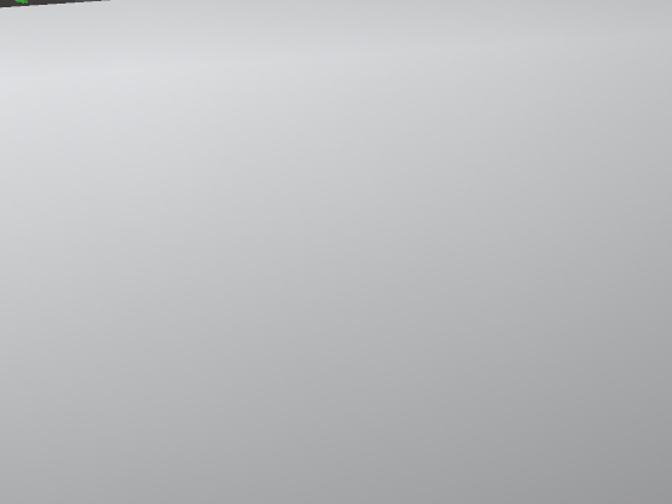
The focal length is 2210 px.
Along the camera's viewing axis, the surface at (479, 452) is 34 centimetres out.
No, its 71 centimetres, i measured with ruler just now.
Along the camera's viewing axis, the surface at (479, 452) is 71 centimetres out.
